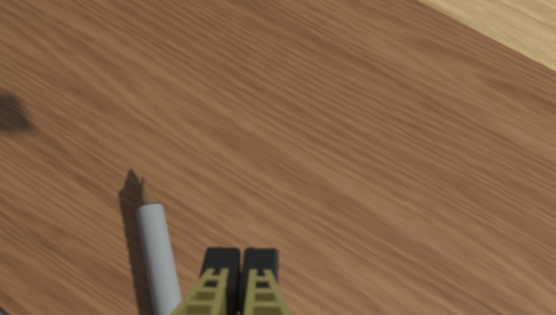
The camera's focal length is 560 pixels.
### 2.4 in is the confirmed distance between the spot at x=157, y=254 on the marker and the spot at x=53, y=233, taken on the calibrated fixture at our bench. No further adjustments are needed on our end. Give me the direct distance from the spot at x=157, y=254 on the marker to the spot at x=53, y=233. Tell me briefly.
2.4 in

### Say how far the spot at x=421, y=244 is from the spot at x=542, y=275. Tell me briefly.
It comes to 2.7 in.

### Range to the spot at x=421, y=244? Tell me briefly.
The camera is 12.5 in from the spot at x=421, y=244.

